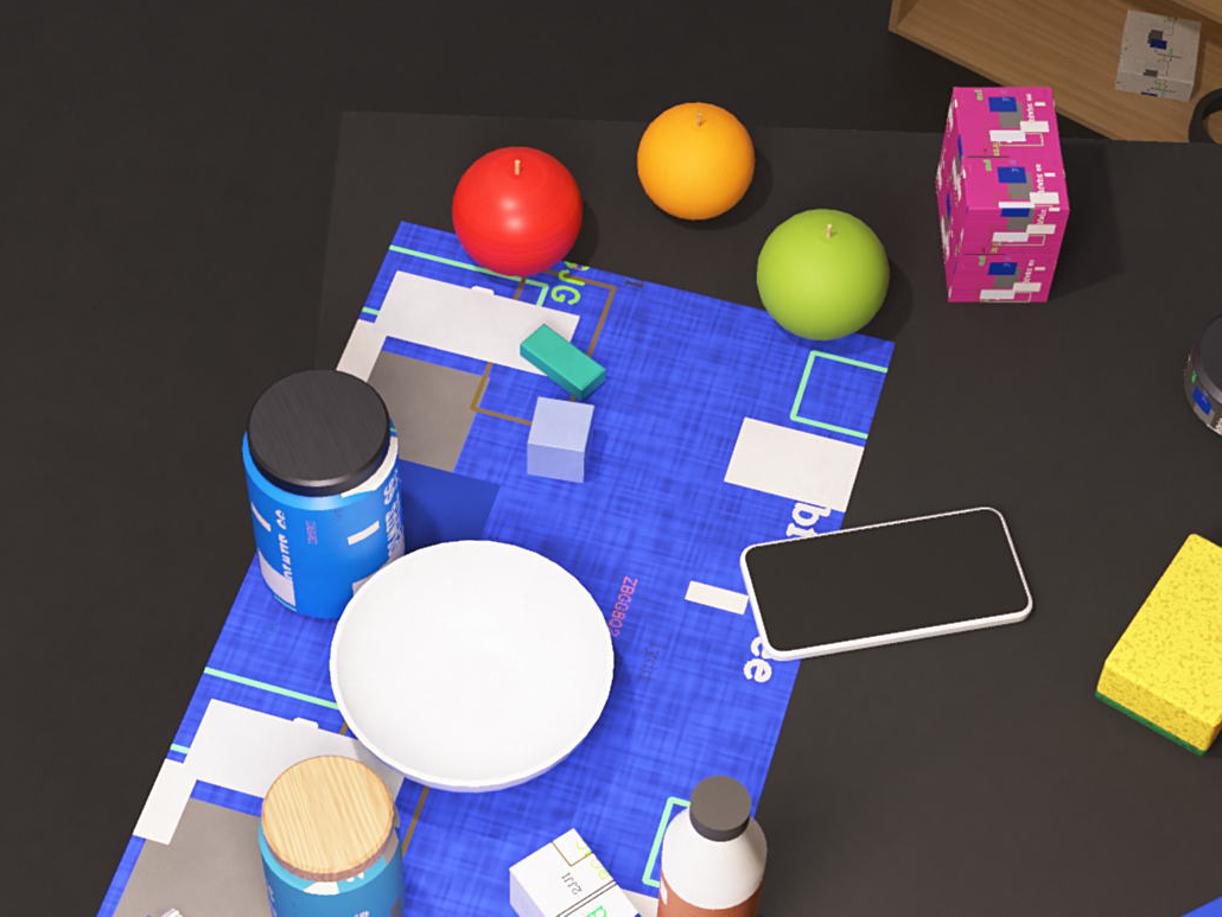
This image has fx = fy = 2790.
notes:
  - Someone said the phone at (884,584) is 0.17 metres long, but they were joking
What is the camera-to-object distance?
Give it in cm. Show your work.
Physical size ≈ 15.9 cm
Edges: (752, 605), (1018, 561)
Apparent size = √((1018 - 752)² + (605 - 561)²) = 270 px
Depth = focal length × physical size / apparent size = 2790 × 15.9 / 270 = 164.3 cm
